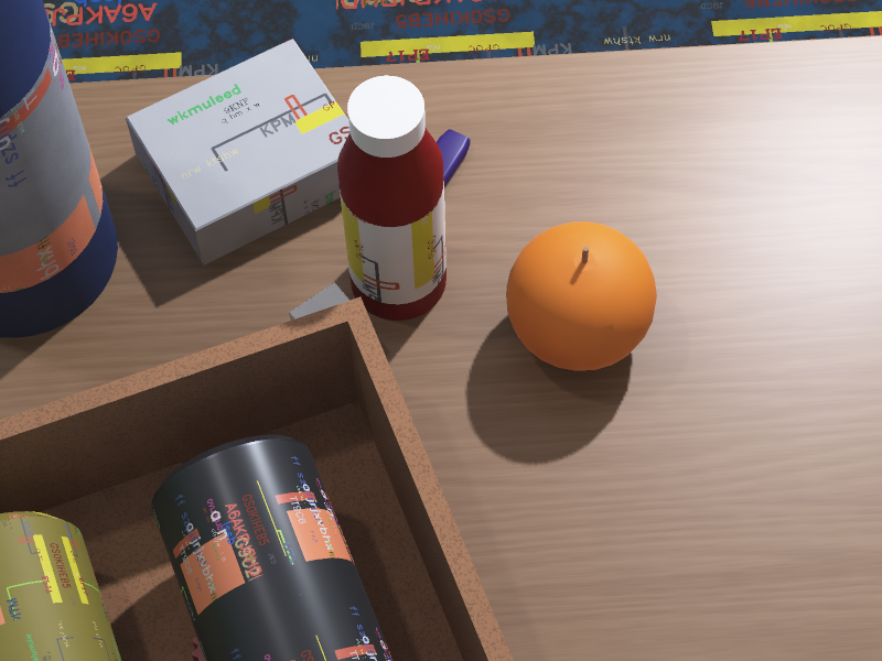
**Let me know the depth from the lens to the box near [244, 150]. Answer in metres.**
0.85m

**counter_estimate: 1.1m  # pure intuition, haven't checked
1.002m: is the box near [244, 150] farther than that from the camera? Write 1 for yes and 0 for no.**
0

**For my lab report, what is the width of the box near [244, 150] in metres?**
0.089m

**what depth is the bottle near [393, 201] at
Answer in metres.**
0.758m

